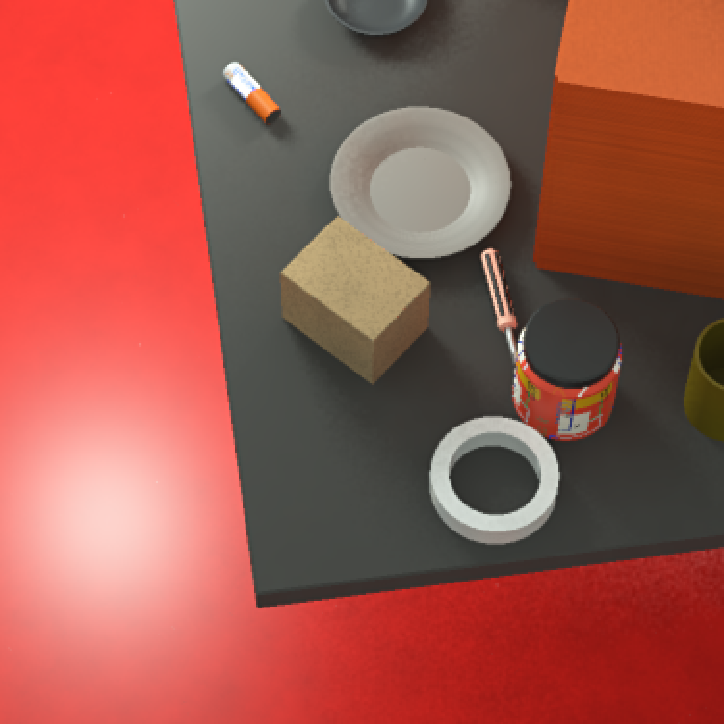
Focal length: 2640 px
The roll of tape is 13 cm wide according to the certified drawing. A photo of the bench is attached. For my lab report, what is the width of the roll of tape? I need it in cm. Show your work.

Real span = 13.0 cm, as given
There's nothing to calculate: the width is 13.0 cm.
